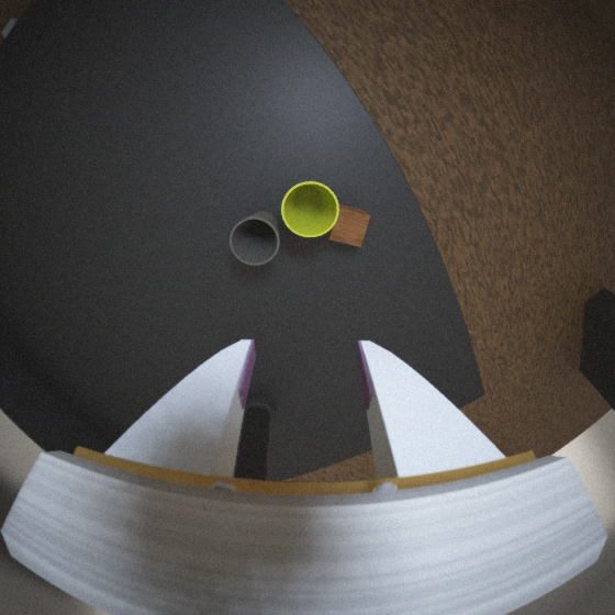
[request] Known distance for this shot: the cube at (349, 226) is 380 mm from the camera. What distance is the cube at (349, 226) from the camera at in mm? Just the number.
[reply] 380
